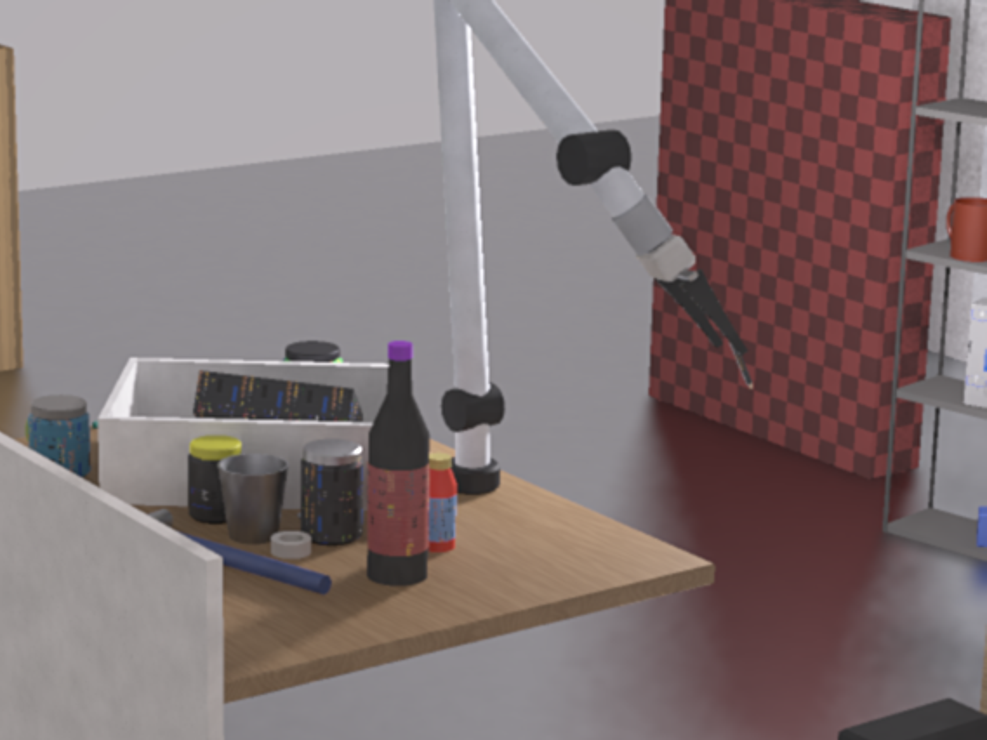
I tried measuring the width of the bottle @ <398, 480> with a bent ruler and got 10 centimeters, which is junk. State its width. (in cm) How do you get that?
Distance: about 326.5 cm
Edge pixels: (369, 463), (428, 463)
Apparent span = 428 - 369 = 59 px
Focal length: about 2660 px
True span = distance * apparent span / focal length = 326.5 * 59 / 2660 = 7.2 cm
